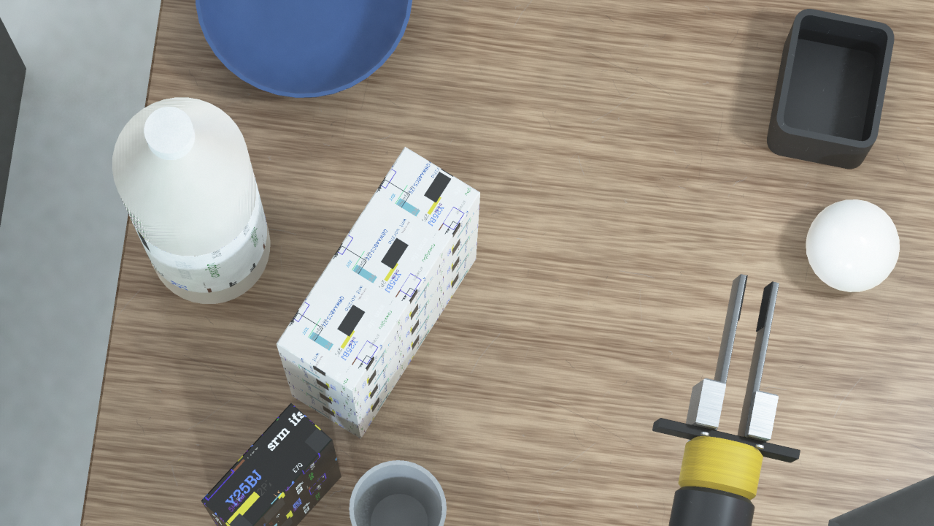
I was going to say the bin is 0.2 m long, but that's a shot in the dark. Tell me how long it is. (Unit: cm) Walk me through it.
Depth ≈ 194.7 cm
Endpoints: (817, 162), (844, 15)
Size in the image = √((844 - 817)² + (162 - 15)²) = 149 px
Focal length ≈ 2680 px
Physical size = depth · size in the image / focal length = 194.7 · 149 / 2680 = 10.8 cm
